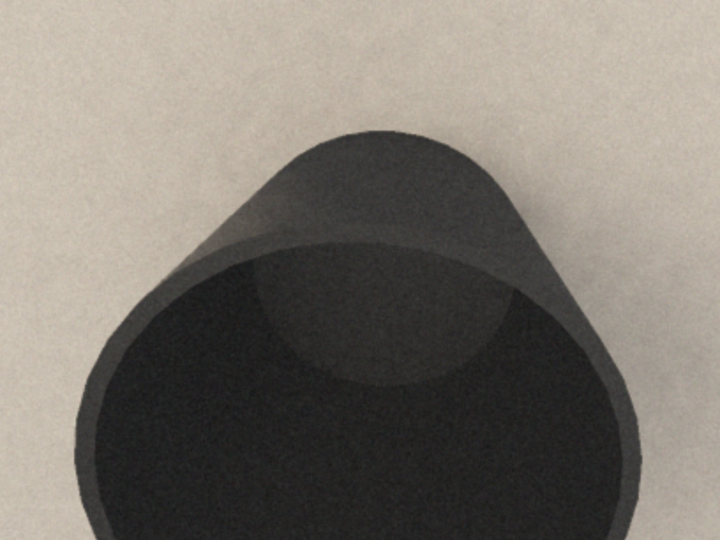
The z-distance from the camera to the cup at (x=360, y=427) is 24.5 centimeters.
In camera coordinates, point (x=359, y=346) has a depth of 25.3 centimeters.
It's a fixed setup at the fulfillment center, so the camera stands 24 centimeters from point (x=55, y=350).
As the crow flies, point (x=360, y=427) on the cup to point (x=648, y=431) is 6.3 centimeters.
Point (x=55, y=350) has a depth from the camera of 24 centimeters.
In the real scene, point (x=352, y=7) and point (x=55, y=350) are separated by 9.3 centimeters, point to point.
